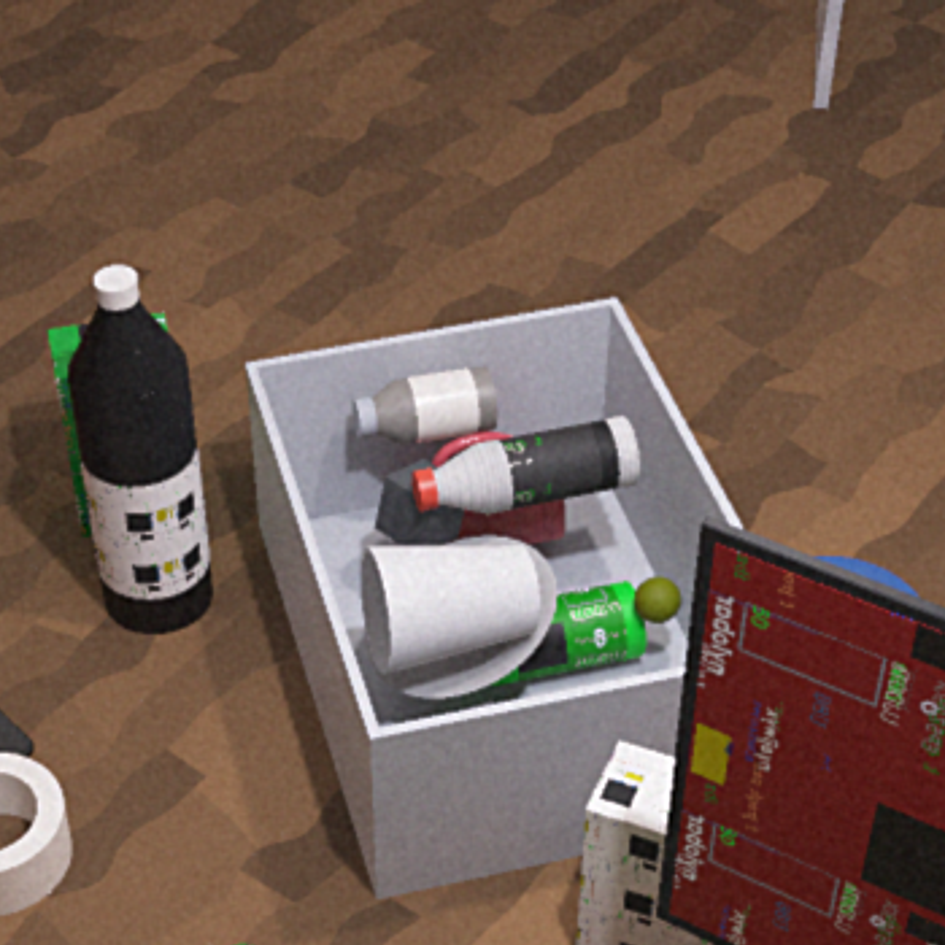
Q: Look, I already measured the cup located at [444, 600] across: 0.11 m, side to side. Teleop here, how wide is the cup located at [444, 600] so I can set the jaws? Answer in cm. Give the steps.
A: Actual size ≈ 11.0 cm, as given
There's nothing to calculate: the width is 11.0 cm.
